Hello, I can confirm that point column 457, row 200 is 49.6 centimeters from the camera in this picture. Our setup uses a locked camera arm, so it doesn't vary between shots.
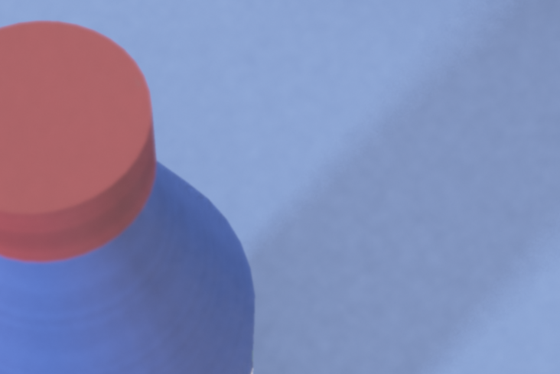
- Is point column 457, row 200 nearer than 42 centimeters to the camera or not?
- No
